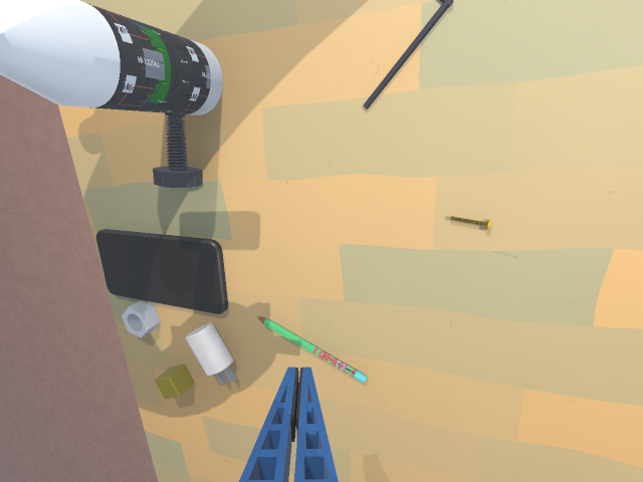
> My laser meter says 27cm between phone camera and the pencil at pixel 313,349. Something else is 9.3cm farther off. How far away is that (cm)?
36.3
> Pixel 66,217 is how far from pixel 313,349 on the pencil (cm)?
125.9
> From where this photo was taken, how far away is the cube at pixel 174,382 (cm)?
32
